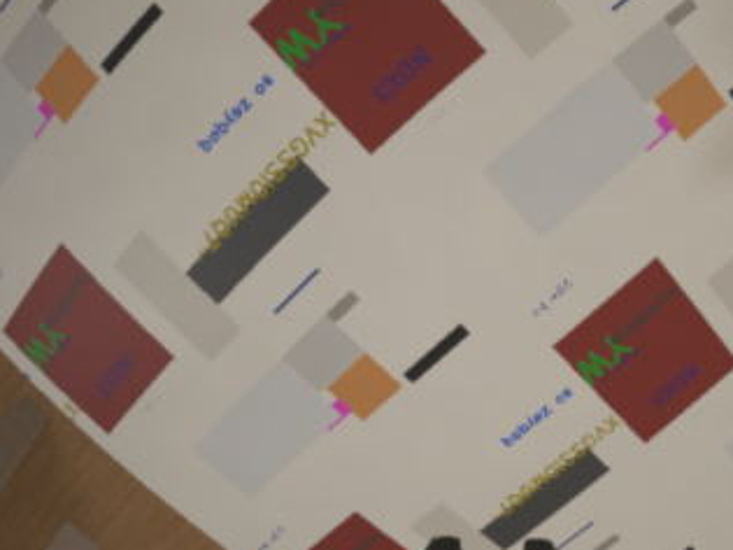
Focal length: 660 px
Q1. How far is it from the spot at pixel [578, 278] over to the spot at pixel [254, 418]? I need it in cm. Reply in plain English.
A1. Roughly 13.7 cm.

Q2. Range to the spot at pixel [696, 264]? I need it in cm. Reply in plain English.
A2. Close to 22.9 cm.

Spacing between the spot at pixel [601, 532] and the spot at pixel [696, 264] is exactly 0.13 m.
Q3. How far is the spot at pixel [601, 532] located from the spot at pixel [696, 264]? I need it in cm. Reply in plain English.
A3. Straight line: 13 cm.

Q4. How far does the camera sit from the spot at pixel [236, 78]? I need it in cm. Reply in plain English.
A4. It's 22.4 cm away.

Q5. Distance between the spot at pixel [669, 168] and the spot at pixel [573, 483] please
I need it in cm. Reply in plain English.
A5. I get 13.7 cm.

